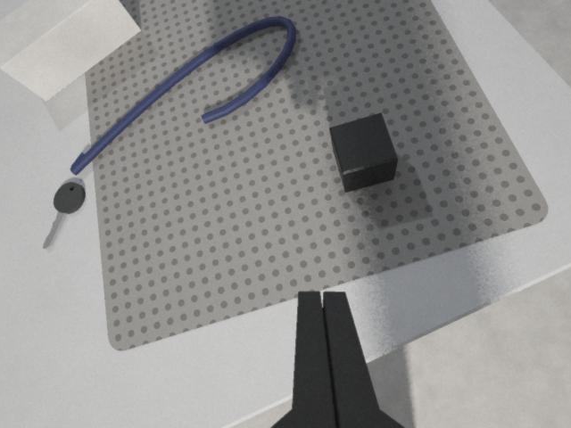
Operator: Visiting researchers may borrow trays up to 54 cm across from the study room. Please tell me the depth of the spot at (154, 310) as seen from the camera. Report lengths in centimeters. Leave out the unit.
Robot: 22
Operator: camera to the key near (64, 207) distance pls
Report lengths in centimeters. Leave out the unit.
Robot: 25.4
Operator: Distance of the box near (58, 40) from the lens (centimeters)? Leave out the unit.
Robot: 26.4
